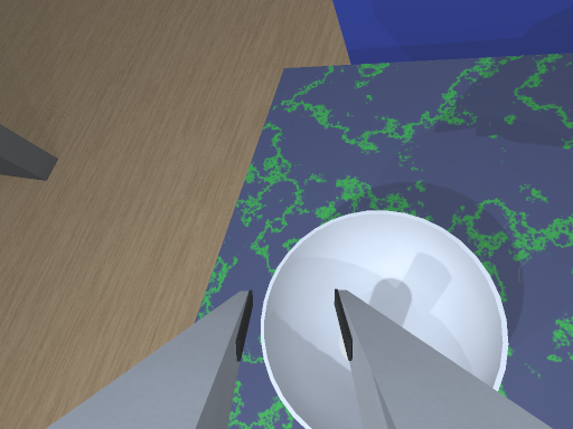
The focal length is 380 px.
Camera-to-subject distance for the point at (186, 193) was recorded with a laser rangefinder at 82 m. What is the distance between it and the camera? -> Roughly 1.415 m. The 82 m figure must have the wrong number or unit.
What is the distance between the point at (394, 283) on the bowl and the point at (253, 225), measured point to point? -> approx. 0.159 m
